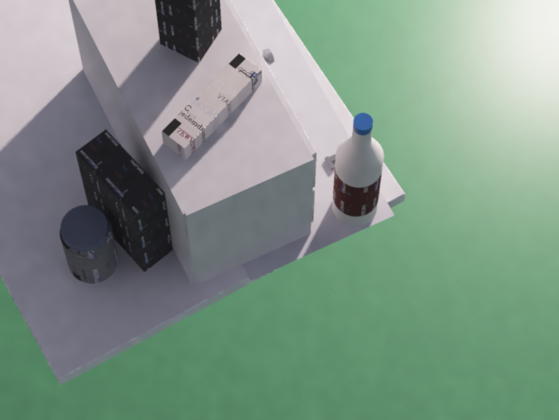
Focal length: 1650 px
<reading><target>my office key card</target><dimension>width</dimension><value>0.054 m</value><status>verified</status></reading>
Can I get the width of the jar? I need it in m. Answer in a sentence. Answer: The width of the jar is 0.08 m.
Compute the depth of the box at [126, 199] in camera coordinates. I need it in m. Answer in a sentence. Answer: Along the camera's viewing axis, the box at [126, 199] is 2.54 m out.
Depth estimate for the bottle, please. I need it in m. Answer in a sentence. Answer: The camera sees the bottle at a depth of 2.59 m.
